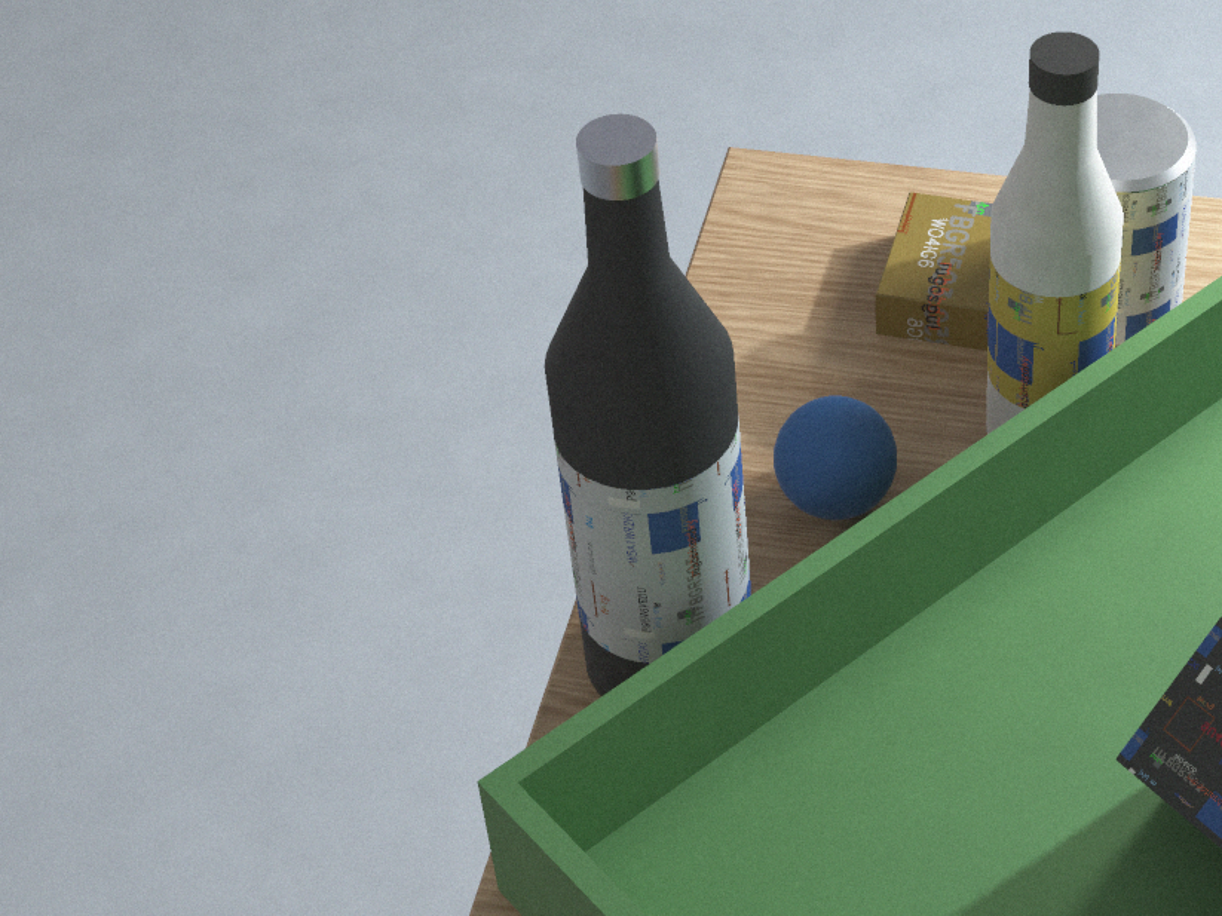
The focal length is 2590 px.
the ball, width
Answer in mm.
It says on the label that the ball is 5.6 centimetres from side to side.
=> 56mm.
